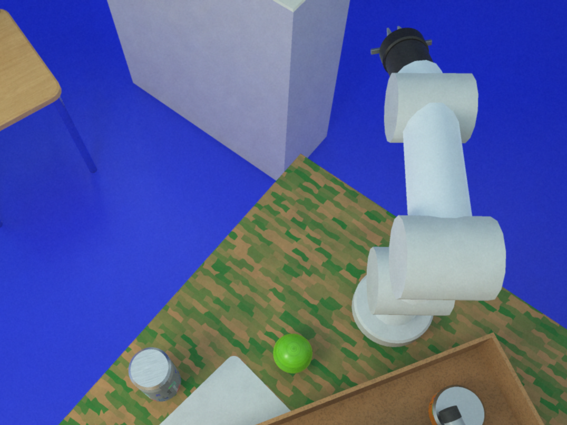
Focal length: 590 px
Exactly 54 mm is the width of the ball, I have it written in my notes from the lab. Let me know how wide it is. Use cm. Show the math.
Real span ≈ 5.4 cm (given)
No estimate is needed, so the answer is 5.4 cm.
